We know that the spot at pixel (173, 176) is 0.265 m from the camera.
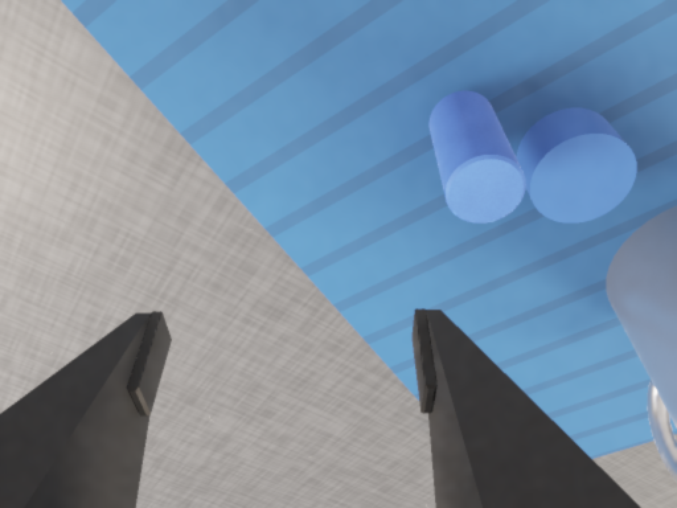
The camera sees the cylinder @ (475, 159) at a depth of 0.187 m.
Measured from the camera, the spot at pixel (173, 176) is 0.265 m away.
